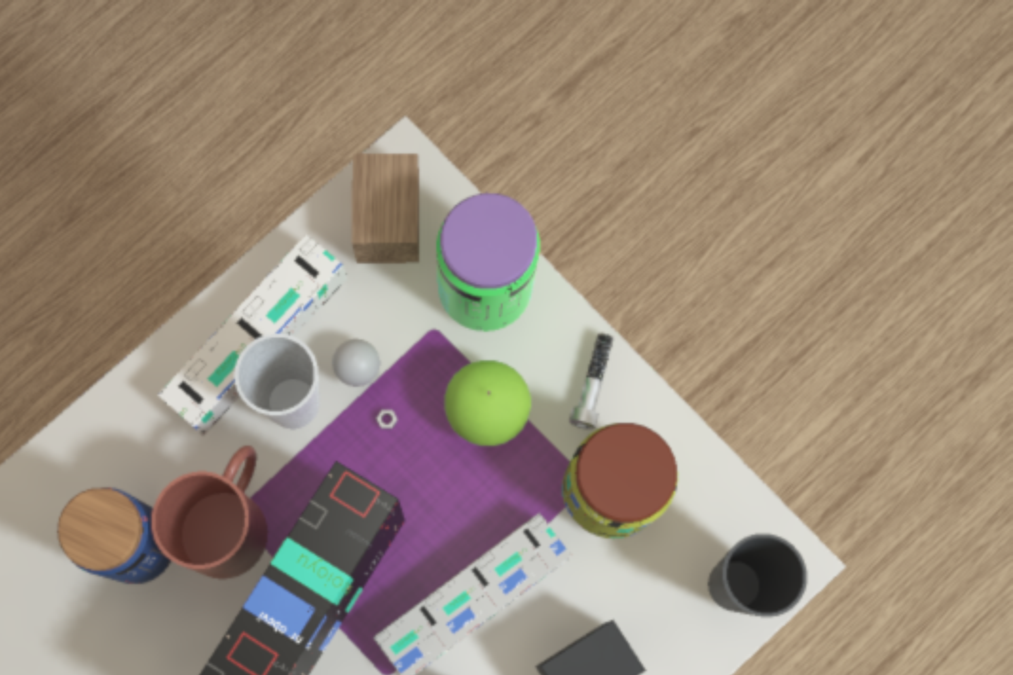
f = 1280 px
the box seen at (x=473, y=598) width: 1.8 inches
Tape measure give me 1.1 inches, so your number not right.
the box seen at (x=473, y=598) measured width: 1.1 inches
